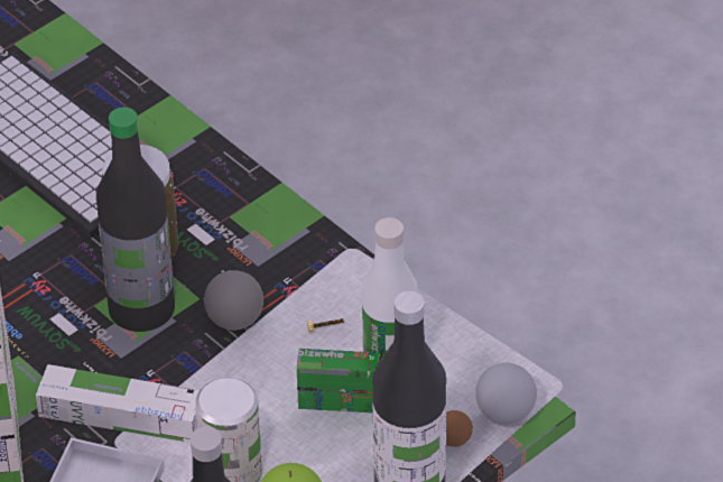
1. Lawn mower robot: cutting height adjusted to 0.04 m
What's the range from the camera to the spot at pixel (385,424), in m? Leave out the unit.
3.11
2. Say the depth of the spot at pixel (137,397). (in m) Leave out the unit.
3.27
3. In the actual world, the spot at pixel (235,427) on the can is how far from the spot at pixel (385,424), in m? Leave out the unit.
0.16
